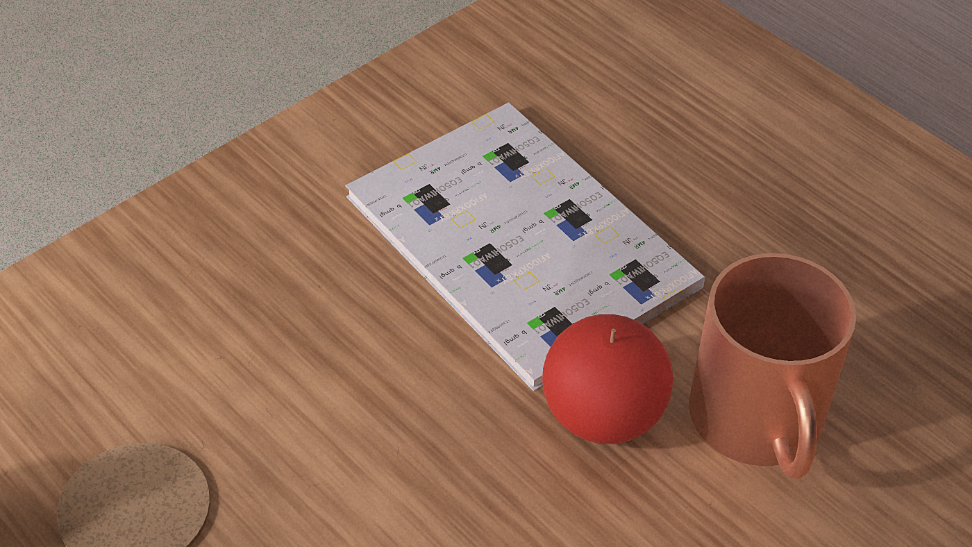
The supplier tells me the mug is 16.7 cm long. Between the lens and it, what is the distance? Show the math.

True size = 16.7 cm (as stated)
Endpoints: (735, 460), (799, 257)
Size in the image = √((799 - 735)² + (460 - 257)²) = 213 px
Focal length ≈ 1510 px
Depth = focal length × true size / size in the image = 1510 × 16.7 / 213 = 118.4 cm
